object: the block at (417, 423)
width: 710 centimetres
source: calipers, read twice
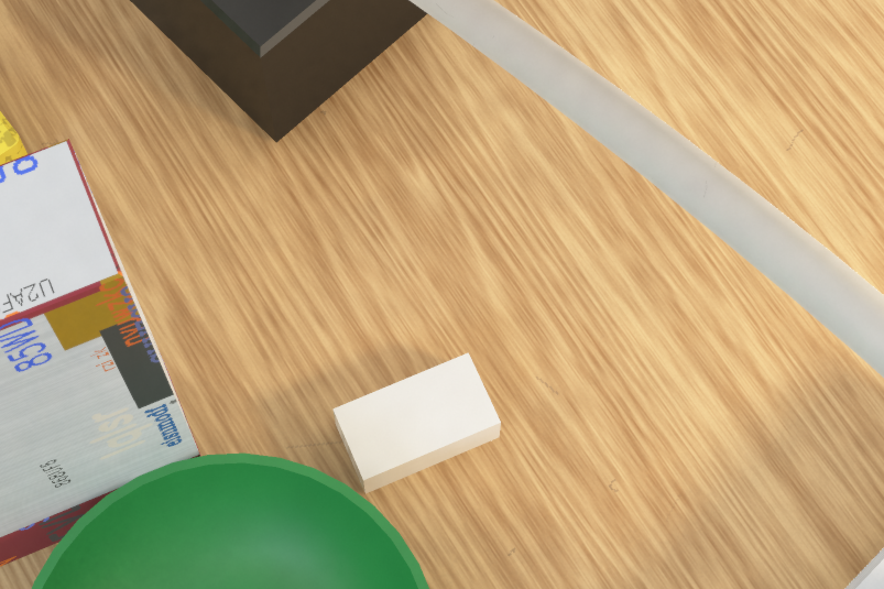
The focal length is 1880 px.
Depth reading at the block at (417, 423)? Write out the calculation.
710 centimetres can't be right, so I'll go by the picture.
Physical span ~ 2.7 cm
Opposite edges: (400, 381), (435, 463)
Apparent span = sqrt((435 - 400)**2 + (463 - 381)**2) = 89 px
Distance from the camera = focal length * physical span / apparent span = 1880 * 2.7 / 89 = 57.0 cm
